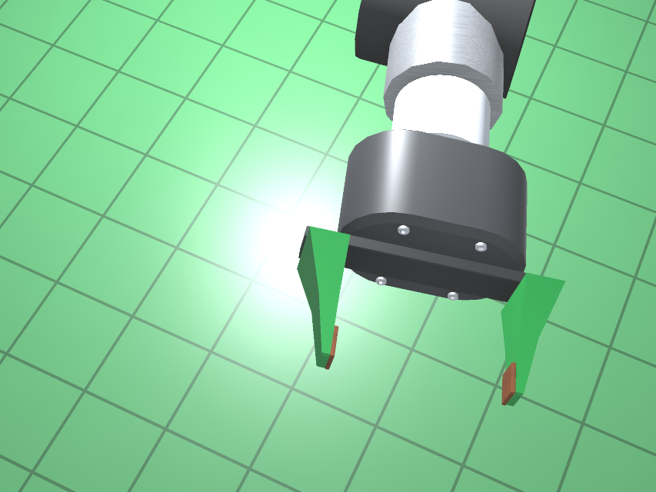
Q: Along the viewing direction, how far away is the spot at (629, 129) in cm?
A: Approx. 65.5cm.
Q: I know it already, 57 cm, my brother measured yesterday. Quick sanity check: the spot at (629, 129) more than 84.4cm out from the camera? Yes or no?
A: No.
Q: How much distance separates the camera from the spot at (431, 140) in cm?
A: Approx. 39.2cm.
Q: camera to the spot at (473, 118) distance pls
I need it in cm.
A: Approx. 41cm.
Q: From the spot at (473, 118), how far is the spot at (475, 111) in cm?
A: Approx. 0.5cm.
